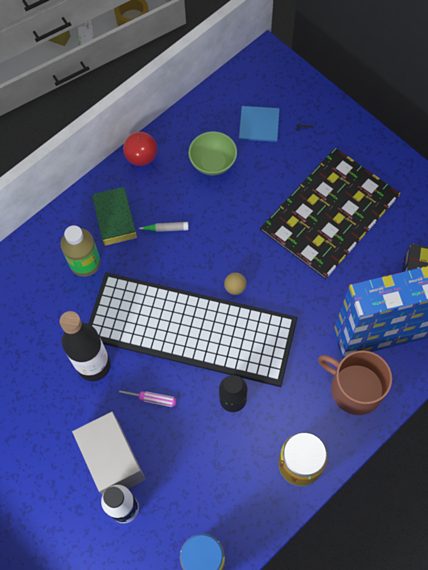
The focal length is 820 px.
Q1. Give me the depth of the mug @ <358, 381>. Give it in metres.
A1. Around 1.41 meters.

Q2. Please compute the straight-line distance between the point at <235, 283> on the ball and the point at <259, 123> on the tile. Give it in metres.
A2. It's about 0.36 meters.

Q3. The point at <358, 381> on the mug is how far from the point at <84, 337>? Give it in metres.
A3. I'd say 0.48 meters.

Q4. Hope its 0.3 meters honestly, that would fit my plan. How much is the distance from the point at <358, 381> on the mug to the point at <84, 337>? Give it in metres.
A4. Just about 0.48 meters.

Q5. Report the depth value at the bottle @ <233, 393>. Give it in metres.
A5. It's 1.32 meters away.

